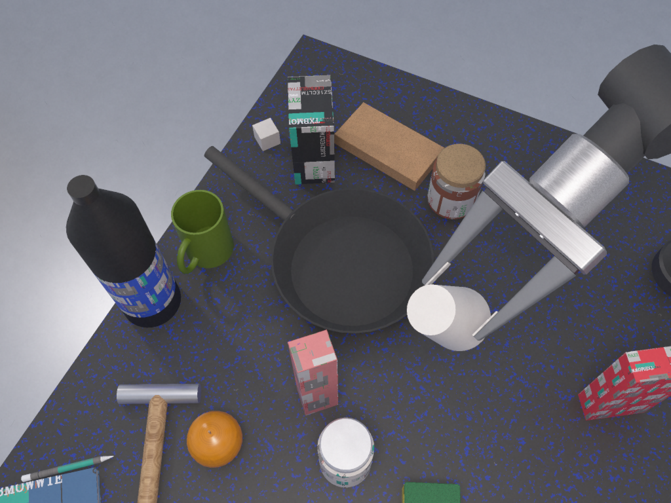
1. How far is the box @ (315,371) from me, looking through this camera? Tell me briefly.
The box @ (315,371) is at a depth of 77.5 centimetres.
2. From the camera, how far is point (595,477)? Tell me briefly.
The distance between the lens and point (595,477) is 88.8 centimetres.
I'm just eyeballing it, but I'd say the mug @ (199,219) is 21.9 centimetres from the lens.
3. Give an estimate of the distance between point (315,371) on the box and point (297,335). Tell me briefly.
Point (315,371) on the box and point (297,335) are 21.2 centimetres apart.
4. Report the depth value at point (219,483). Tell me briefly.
The camera depth at point (219,483) is 88.8 centimetres.
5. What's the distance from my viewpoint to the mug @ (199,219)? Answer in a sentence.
Relative to the camera, the mug @ (199,219) sits at a depth of 103.9 centimetres.
